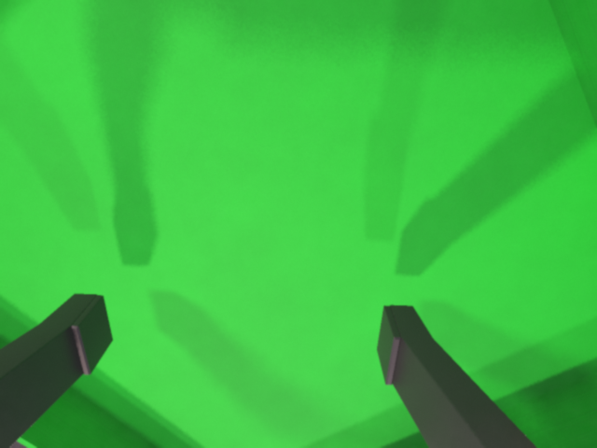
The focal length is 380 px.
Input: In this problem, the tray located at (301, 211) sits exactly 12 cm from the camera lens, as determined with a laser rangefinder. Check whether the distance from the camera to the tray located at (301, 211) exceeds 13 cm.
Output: no
